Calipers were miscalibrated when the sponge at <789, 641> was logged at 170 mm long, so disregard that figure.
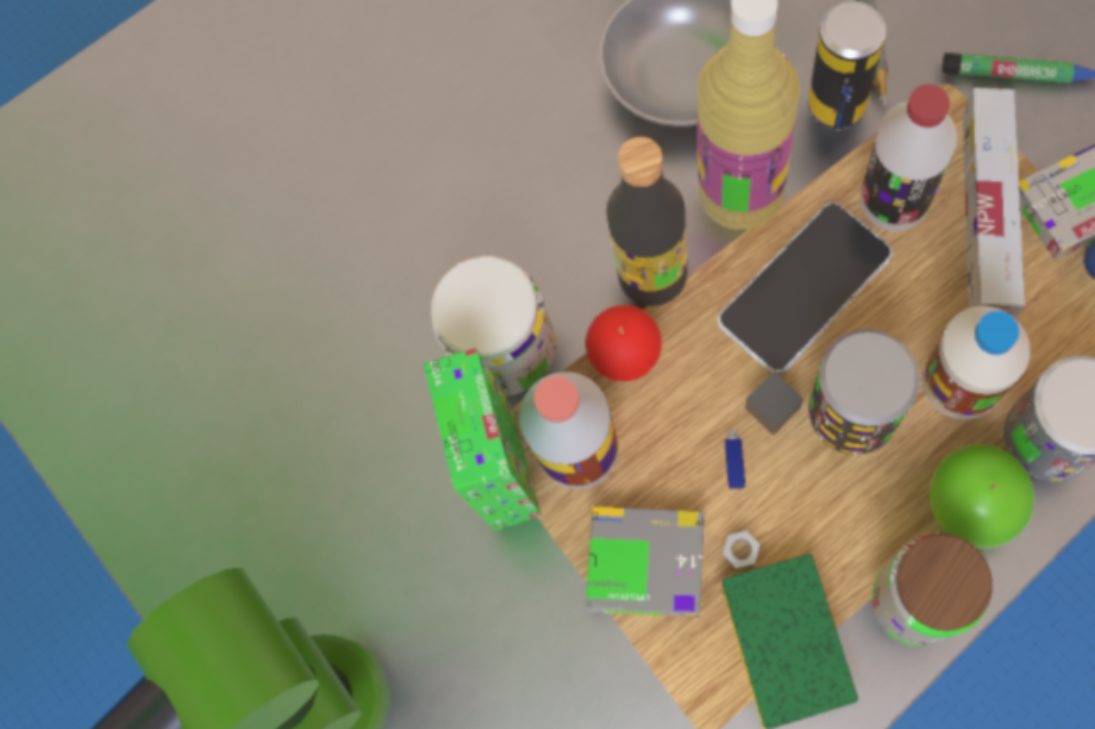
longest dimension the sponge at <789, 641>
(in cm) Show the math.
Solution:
Depth: about 92.3 cm
Edge pixels: (766, 567), (811, 716)
Span in pixels = sqrt((811 - 766)^2 + (716 - 567)^2) = 156 px
Focal length: about 1240 px
Physical span = depth * span in pixels / focal length = 92.3 * 156 / 1240 = 11.6 cm
